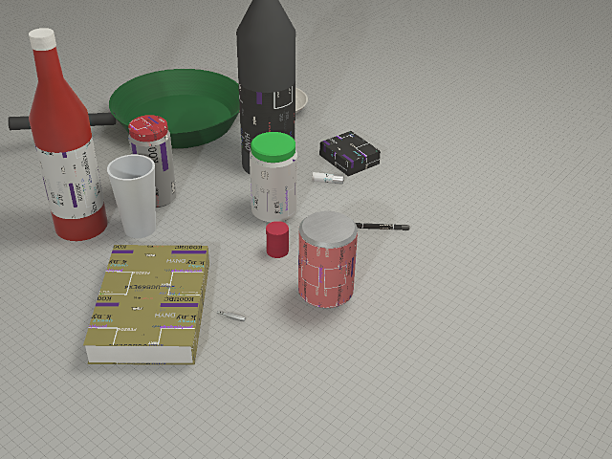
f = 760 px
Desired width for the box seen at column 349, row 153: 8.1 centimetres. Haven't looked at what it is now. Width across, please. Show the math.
Depth ~ 126.3 cm
Opposite edges: (328, 139), (369, 167)
Apparent span = sqrt((369 - 328)**2 + (167 - 139)**2) = 50 px
True span = depth * apparent span / focal length = 126.3 * 50 / 760 = 8.3 cm
